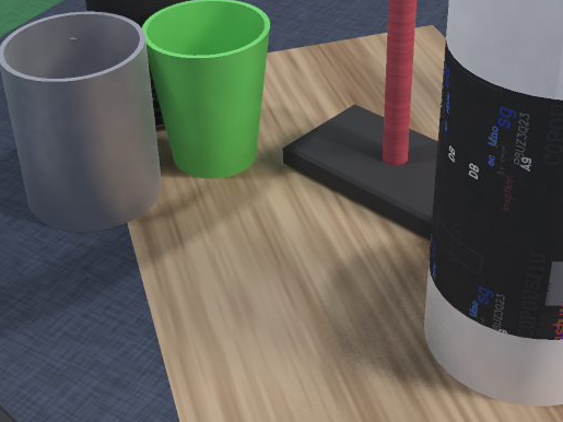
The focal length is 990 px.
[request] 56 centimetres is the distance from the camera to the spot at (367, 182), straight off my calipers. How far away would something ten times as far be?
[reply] 560 centimetres
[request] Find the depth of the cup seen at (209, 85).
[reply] 54.3 centimetres
